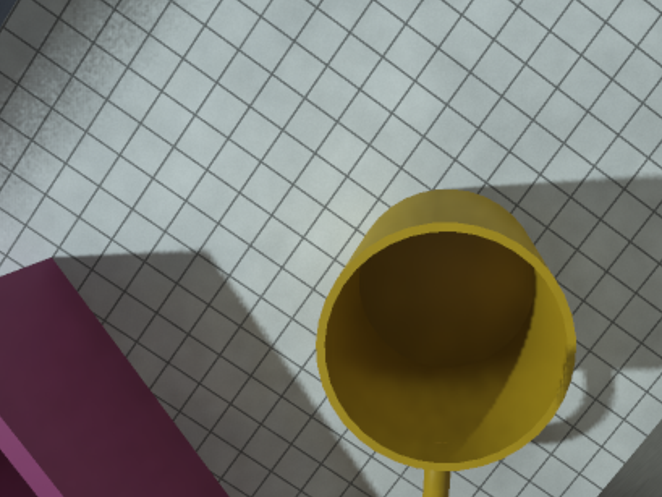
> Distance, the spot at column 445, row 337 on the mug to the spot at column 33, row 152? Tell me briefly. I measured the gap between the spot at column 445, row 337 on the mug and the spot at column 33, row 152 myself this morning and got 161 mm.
161 mm
